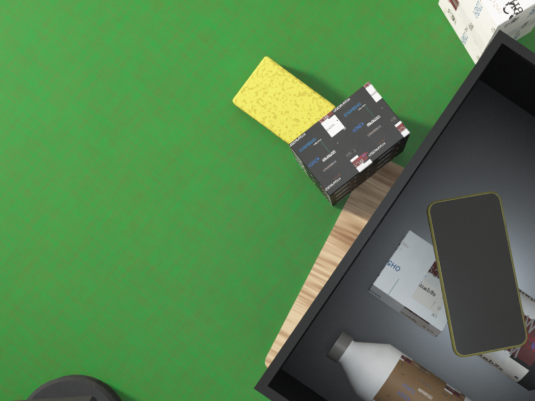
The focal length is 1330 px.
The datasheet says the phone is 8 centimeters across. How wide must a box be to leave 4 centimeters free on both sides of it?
16 centimeters
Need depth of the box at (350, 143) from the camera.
132 centimeters
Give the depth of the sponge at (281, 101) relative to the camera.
148 centimeters
